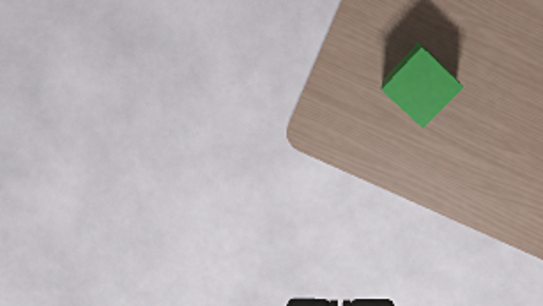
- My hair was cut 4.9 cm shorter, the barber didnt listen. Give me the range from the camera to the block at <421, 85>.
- ~35.8 cm
